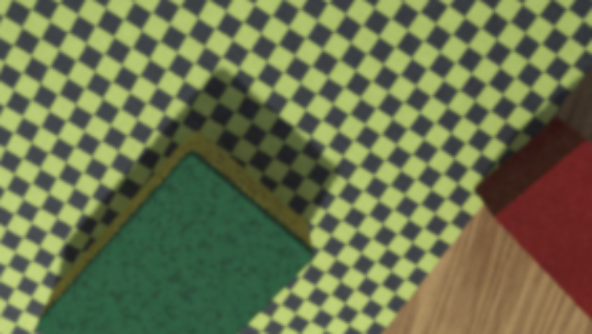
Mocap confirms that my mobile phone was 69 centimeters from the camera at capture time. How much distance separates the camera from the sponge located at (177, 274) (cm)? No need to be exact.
35 centimeters.

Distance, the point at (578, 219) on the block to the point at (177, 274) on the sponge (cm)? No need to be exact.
16 centimeters.

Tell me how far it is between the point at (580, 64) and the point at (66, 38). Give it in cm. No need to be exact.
21 centimeters.

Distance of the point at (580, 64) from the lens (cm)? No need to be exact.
36 centimeters.

